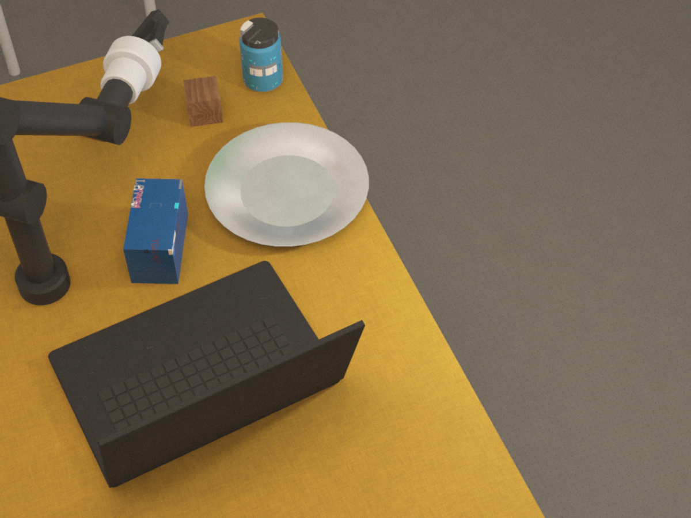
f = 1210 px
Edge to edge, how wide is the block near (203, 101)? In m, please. 0.05
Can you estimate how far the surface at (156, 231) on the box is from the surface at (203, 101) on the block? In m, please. 0.29
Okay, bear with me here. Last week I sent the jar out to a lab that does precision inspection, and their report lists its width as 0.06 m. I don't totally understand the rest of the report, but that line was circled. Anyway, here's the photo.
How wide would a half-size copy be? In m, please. 0.03
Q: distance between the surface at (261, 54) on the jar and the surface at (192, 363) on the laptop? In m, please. 0.5
